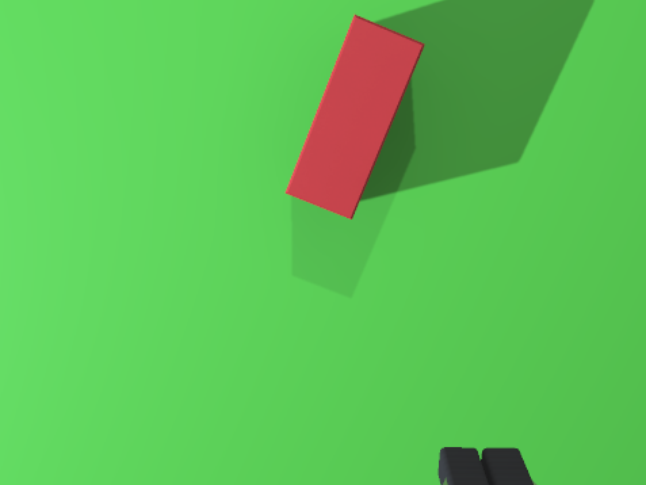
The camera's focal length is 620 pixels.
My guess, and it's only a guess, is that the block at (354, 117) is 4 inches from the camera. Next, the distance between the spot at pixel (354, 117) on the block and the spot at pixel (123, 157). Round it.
around 4 inches

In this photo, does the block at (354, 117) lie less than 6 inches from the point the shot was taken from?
nope

